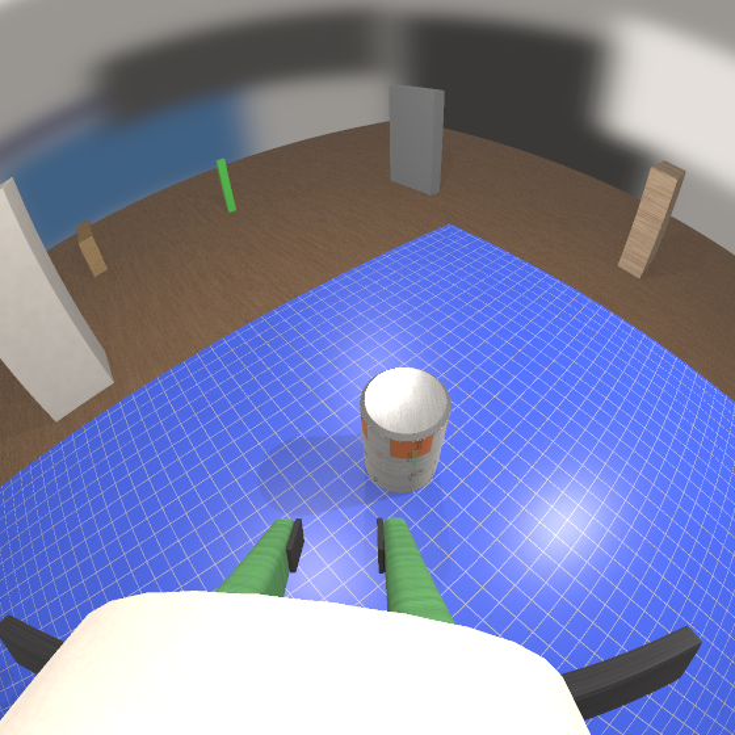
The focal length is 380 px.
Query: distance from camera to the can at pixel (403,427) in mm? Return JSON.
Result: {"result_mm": 282}
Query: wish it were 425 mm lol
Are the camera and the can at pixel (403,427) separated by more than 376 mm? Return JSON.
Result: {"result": false}
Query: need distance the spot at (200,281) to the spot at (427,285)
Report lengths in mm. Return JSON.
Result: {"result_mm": 2065}
